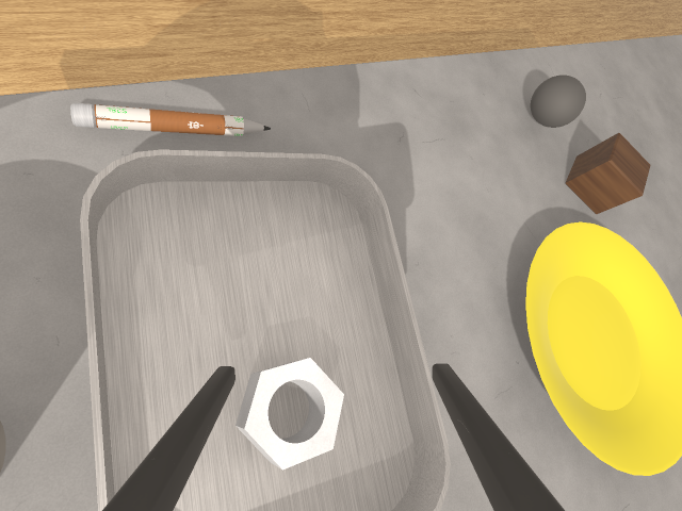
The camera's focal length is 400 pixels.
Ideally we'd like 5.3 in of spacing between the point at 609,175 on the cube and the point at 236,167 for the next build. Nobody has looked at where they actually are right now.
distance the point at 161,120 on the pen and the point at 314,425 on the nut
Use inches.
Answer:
6.3 in
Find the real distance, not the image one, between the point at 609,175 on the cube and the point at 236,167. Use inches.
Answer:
10.9 in
